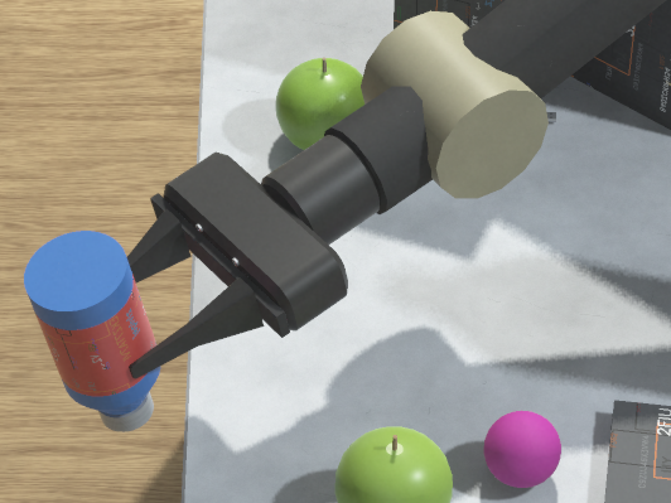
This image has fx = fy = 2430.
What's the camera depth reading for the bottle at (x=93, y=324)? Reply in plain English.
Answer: Its depth is about 1.23 m.
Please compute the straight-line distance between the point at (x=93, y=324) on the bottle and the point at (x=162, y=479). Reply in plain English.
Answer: About 0.98 m.
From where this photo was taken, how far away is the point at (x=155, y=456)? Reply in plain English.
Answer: About 2.21 m from the camera.
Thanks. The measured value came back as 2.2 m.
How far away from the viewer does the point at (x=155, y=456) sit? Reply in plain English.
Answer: You said it's 2.2 m.
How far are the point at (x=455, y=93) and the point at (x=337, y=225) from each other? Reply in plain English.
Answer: I get 0.09 m.
